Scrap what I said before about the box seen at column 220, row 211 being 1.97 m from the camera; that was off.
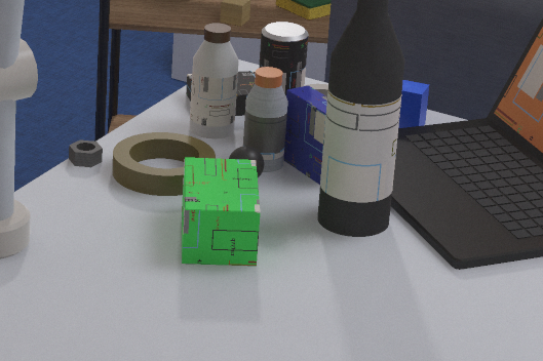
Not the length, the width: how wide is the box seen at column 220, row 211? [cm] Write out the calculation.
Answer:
Depth ≈ 191.7 cm
Edges: (181, 210), (259, 213)
Apparent size = √((259 − 181)² + (213 − 210)²) = 78 px
Focal length ≈ 1940 px
True size = depth × apparent size / focal length = 191.7 × 78 / 1940 = 7.7 cm
